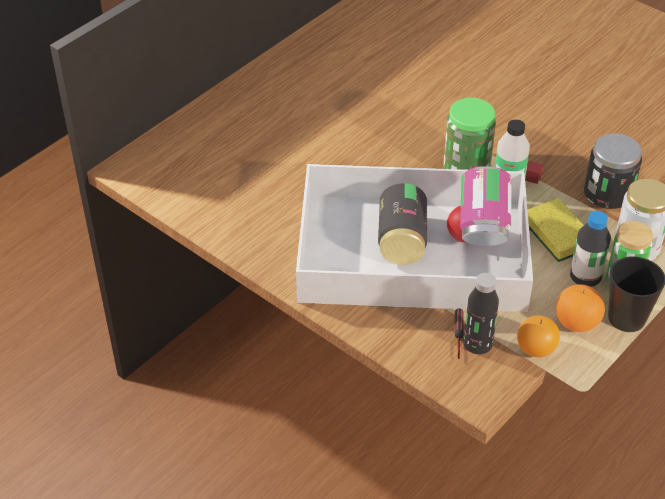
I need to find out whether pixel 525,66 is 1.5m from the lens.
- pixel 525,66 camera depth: 2.46m
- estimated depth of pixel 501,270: 2.06m
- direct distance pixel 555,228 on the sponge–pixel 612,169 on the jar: 0.14m
